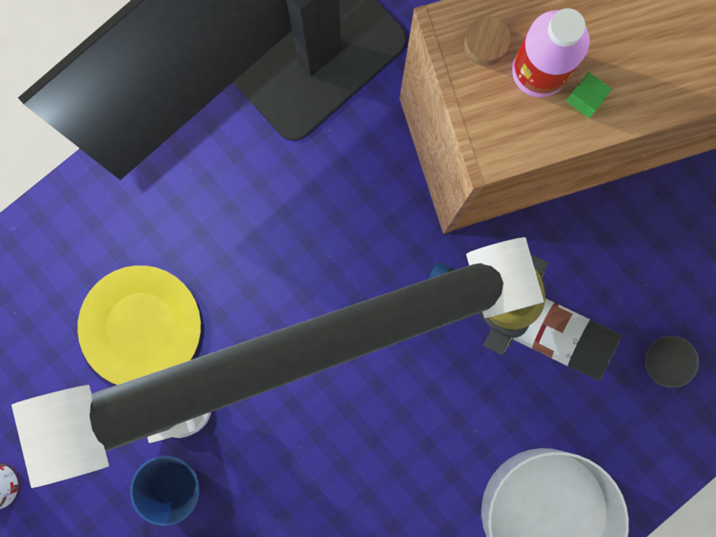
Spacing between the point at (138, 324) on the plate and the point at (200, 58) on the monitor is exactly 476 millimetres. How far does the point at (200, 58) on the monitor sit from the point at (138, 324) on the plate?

476 millimetres

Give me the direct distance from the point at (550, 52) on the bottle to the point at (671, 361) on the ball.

roughly 617 millimetres

